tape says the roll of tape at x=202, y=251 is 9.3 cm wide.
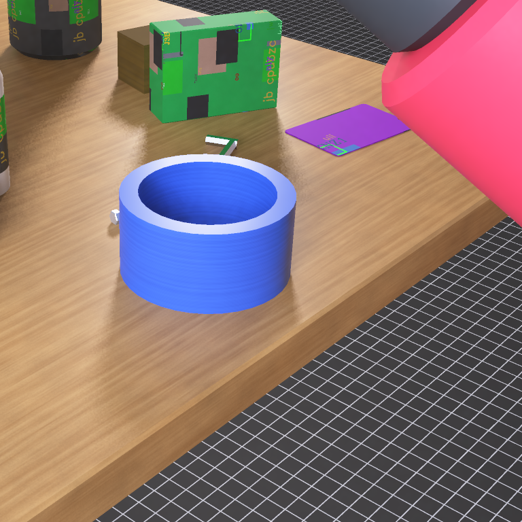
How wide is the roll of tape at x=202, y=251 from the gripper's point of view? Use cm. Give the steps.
True span = 9.3 cm (as stated)
Answer: 9.3 cm
